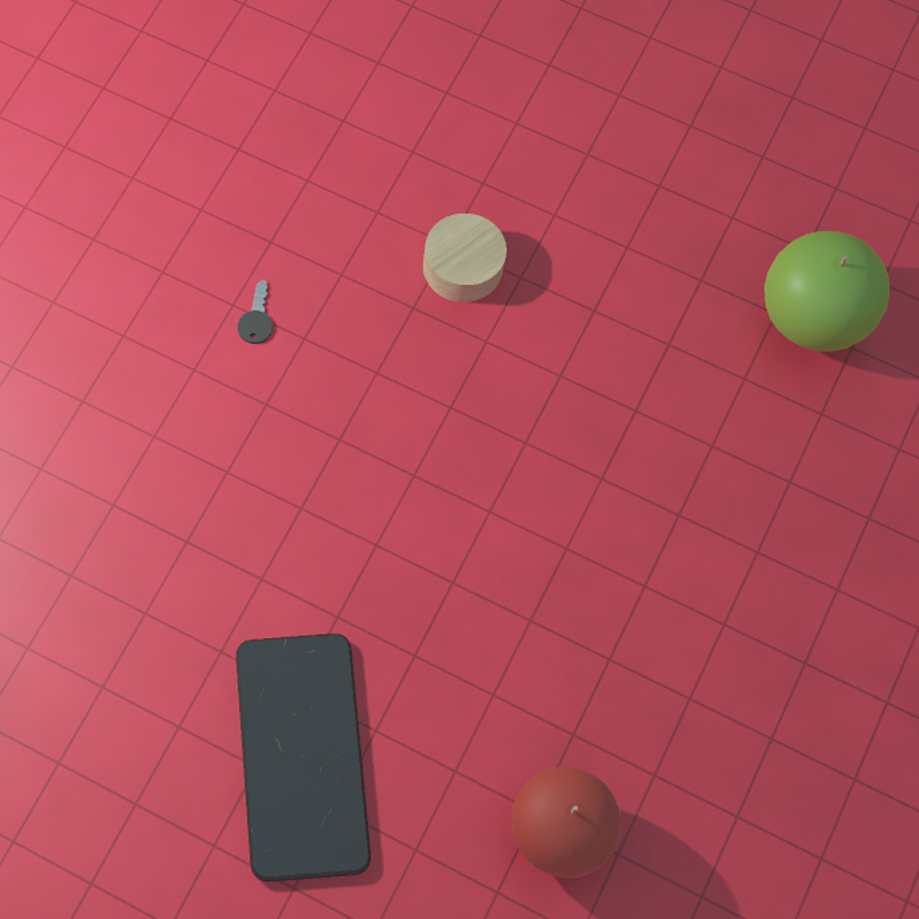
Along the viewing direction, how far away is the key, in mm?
1237
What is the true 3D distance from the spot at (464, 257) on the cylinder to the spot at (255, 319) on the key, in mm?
142
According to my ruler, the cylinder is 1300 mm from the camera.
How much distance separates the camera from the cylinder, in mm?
1300
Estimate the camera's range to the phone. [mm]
1189
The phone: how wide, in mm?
74
